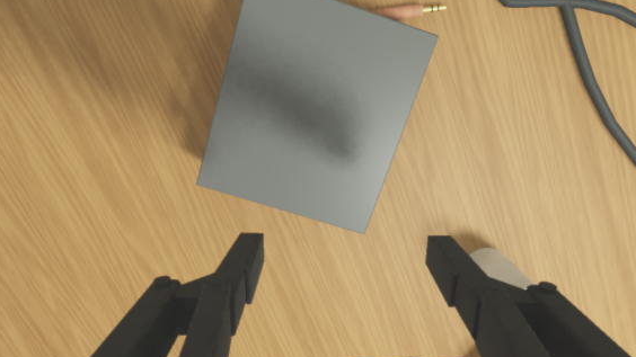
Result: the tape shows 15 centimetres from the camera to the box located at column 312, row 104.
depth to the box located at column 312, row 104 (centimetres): 15
